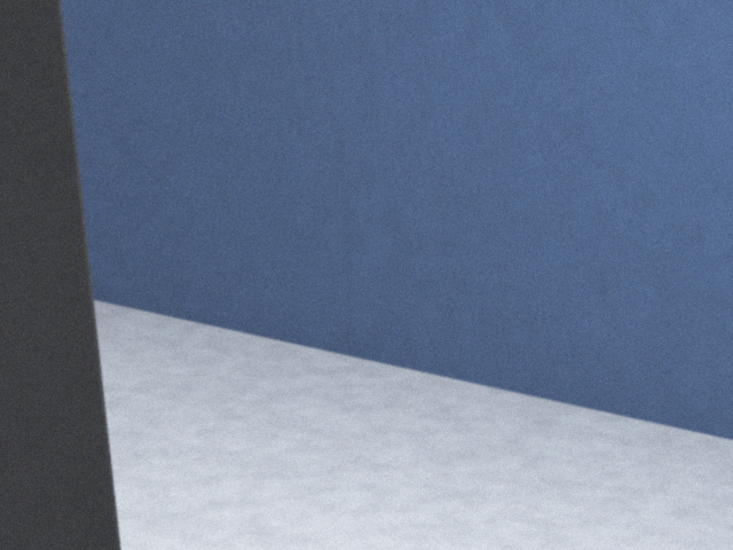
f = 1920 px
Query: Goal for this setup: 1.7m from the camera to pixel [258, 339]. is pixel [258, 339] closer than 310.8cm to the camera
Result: No.
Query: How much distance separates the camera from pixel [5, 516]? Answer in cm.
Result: Approximately 56.3cm.
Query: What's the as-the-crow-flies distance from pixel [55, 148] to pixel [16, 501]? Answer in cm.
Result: Approximately 10.5cm.
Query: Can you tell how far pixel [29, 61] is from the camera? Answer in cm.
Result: Approximately 56cm.
